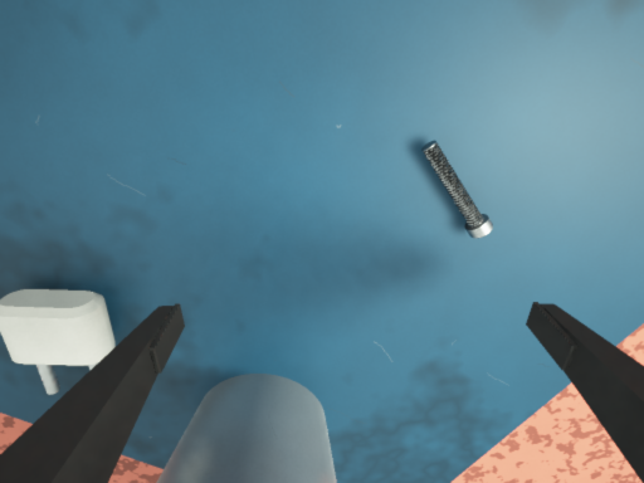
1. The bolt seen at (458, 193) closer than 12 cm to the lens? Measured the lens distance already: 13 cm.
no
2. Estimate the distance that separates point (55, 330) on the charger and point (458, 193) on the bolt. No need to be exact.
16 cm
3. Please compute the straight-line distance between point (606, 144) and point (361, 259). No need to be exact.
10 cm
